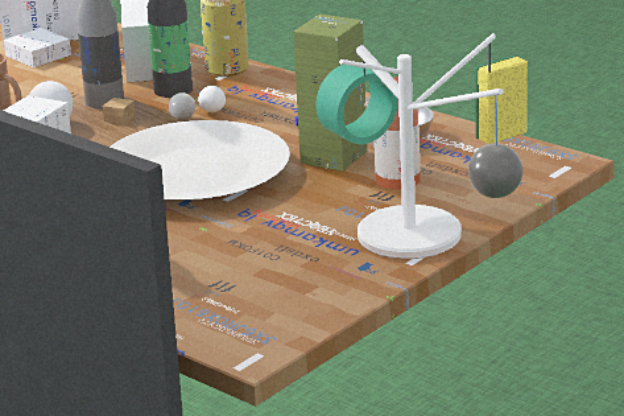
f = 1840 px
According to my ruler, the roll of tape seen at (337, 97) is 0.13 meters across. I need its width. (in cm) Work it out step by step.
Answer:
True size ≈ 13.0 cm, as given
Answer: 13.0 cm
